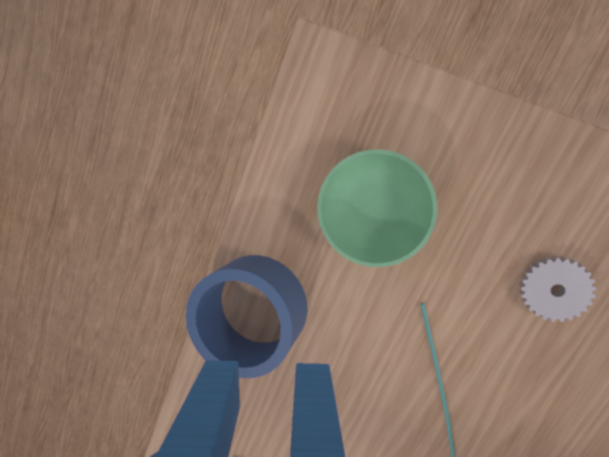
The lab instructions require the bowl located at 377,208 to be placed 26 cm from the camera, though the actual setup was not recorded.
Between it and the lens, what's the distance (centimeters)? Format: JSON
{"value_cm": 32.9}
